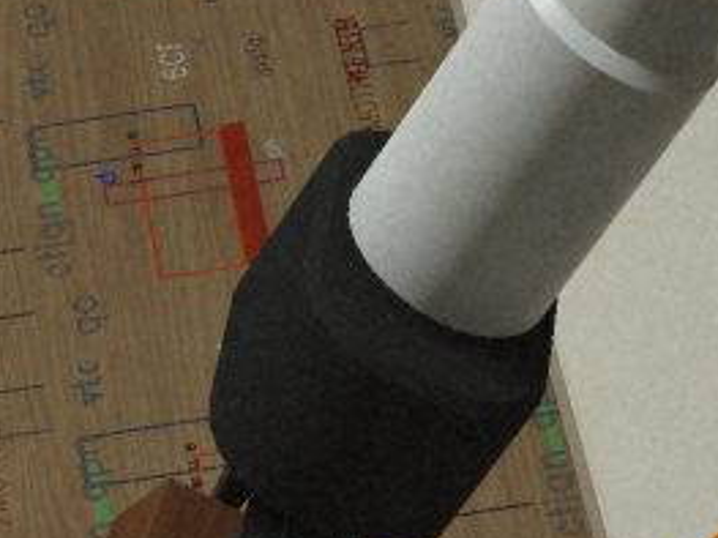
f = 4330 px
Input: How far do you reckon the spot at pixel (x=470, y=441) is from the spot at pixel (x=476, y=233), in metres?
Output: Around 0.045 meters, point to point.
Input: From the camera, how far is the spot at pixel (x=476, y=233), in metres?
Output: 0.897 meters or so.
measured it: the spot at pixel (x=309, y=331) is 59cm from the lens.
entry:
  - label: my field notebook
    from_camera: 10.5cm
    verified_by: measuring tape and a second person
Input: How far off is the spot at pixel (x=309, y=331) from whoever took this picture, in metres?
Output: The stated value is 0.59 meters.
